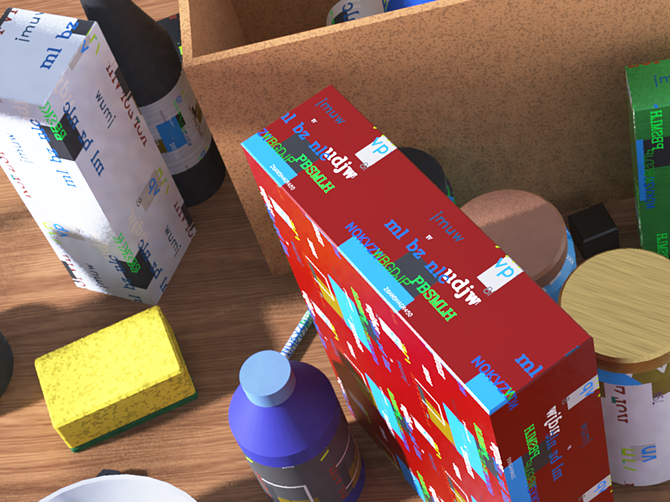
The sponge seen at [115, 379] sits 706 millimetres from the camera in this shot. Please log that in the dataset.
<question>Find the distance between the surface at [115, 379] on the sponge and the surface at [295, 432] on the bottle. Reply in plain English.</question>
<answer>131 millimetres</answer>
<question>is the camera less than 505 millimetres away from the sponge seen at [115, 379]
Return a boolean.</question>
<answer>false</answer>
